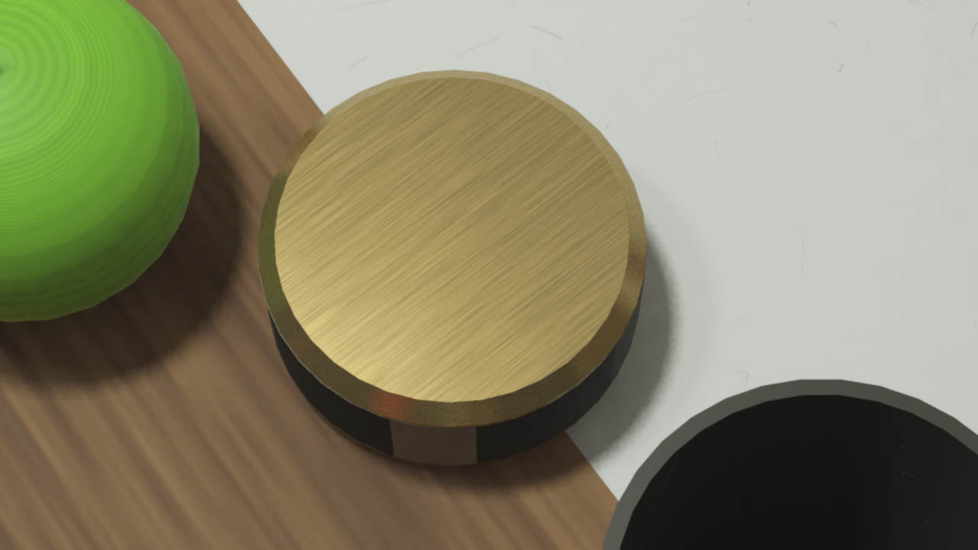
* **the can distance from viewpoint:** 51 cm
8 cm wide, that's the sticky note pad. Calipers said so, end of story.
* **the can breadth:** 8 cm
